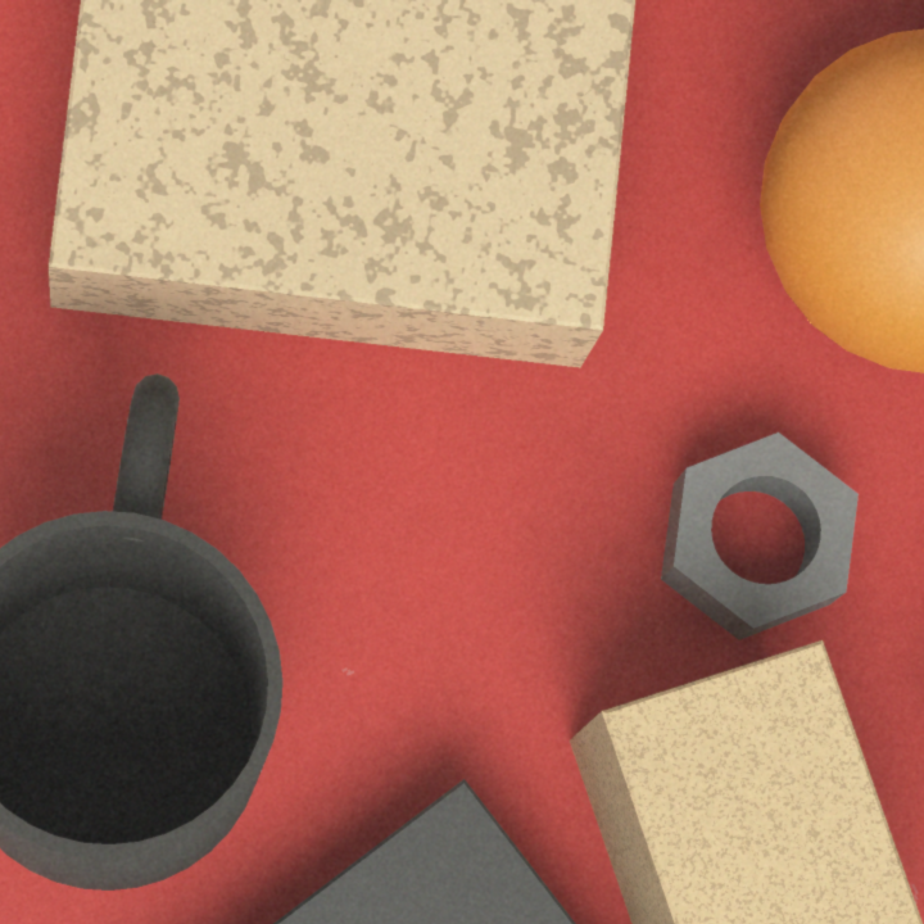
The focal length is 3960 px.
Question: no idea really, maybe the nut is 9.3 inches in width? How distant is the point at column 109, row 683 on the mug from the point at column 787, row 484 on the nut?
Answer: 6.2 inches

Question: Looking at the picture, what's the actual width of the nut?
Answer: 1.7 inches

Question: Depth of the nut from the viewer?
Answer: 34.7 inches

